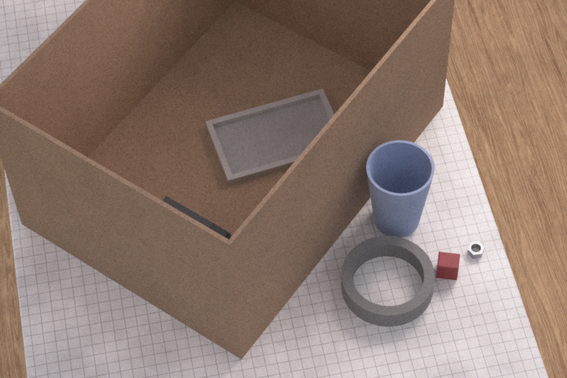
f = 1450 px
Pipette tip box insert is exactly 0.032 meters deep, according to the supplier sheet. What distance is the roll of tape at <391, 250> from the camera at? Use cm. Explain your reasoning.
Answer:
Actual span ≈ 9.7 cm
Edge pixels: (341, 281), (433, 281)
Span in the image = 433 - 341 = 92 px
Distance from the camera = focal length * actual span / span in the image = 1450 * 9.7 / 92 = 152.9 cm
